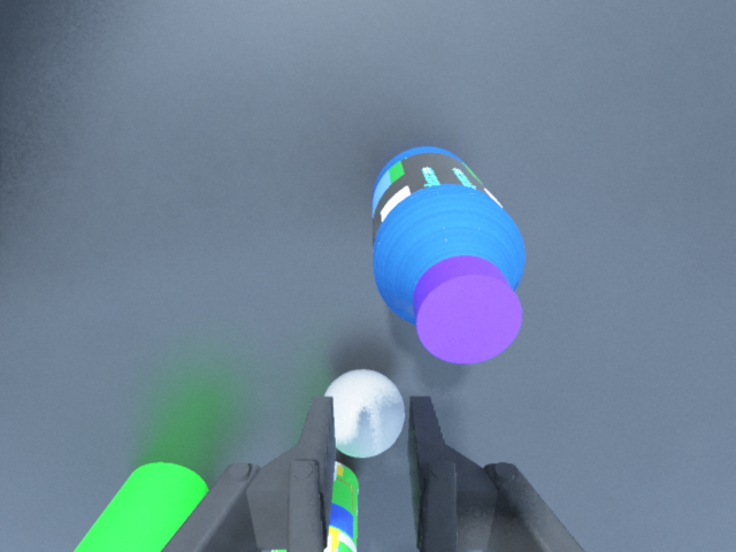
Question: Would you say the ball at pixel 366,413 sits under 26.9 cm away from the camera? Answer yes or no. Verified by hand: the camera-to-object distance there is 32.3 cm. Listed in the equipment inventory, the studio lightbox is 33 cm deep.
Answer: no

